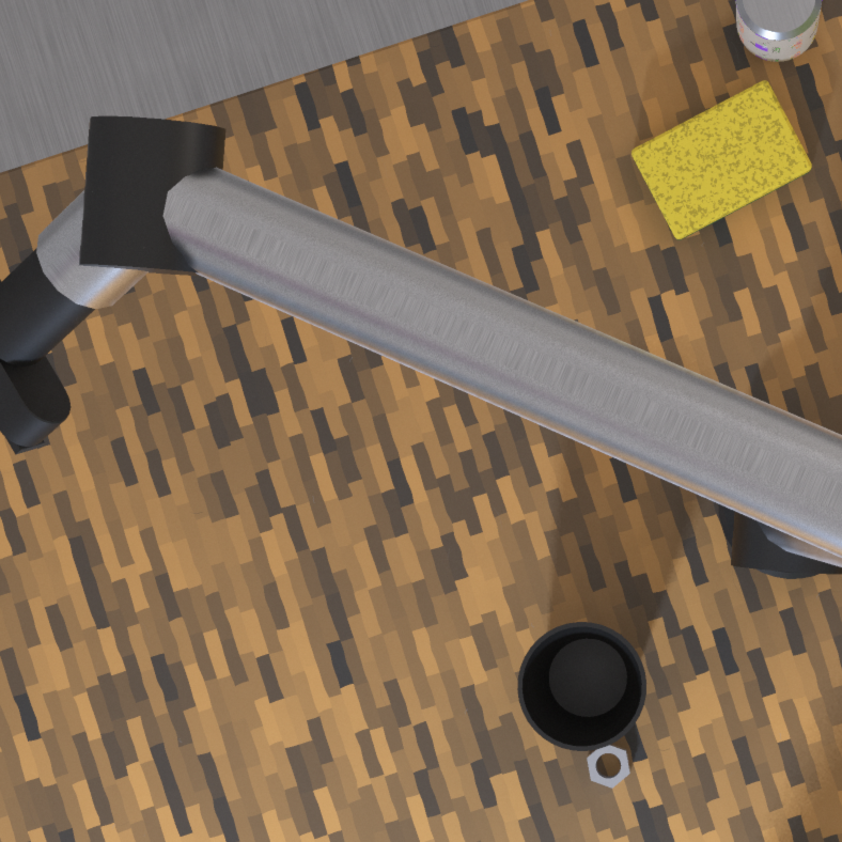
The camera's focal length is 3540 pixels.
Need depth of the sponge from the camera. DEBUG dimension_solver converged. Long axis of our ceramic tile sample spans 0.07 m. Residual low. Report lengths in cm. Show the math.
True span ≈ 10.0 cm
Edges: (653, 196), (790, 124)
Span in the image = sqrt((790 - 653)^2 + (196 - 124)^2) = 155 px
Distance from the camera = focal length * true span / span in the image = 3540 * 10.0 / 155 = 228.4 cm
